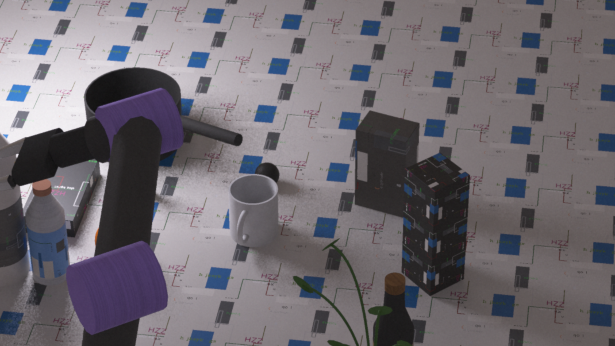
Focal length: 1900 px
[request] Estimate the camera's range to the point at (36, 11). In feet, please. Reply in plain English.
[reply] Close to 12.2 feet.
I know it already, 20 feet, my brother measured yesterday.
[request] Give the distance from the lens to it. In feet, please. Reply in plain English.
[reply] From what you told me, 20 feet.
